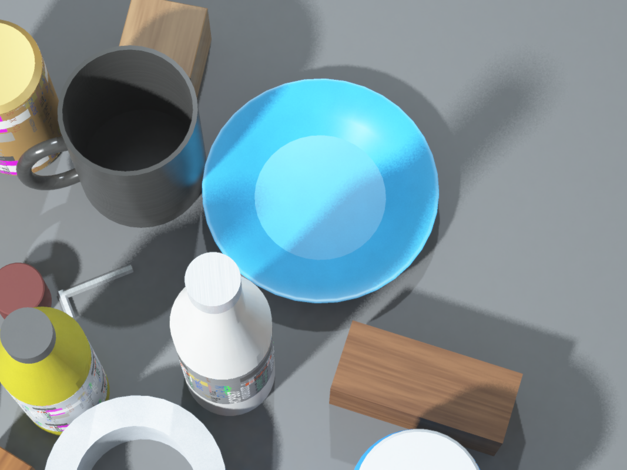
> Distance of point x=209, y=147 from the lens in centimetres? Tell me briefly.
114.8 centimetres.
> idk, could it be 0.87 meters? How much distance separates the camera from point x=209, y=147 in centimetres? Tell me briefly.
Its depth is about 114.8 centimetres.
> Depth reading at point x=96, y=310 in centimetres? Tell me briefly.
The depth is 111.3 centimetres.
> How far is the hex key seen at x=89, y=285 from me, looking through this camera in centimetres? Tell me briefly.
111.3 centimetres, roughly.
